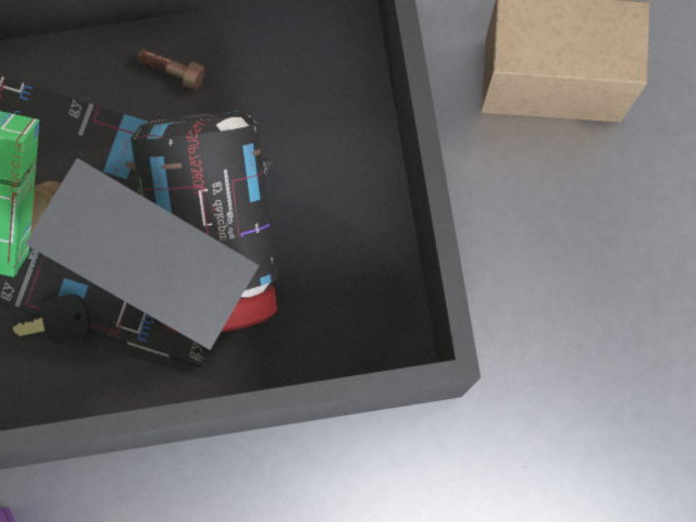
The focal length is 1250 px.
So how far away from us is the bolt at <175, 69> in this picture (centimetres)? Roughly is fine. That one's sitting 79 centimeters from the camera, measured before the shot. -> 79 centimeters
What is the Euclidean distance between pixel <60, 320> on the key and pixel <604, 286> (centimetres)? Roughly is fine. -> 34 centimeters
